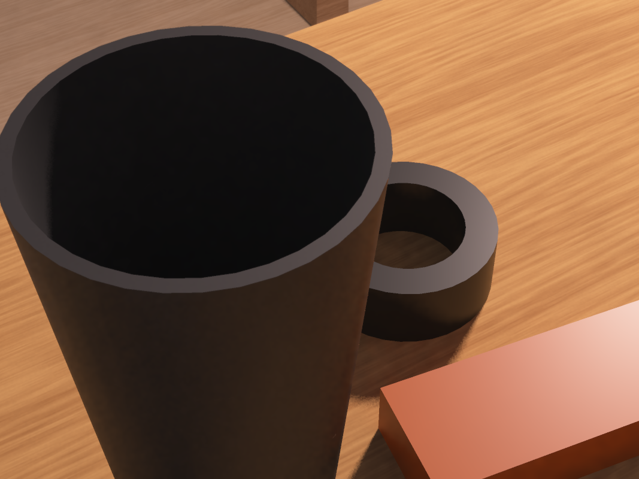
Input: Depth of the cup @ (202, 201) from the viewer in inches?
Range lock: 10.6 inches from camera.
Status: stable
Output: 10.6
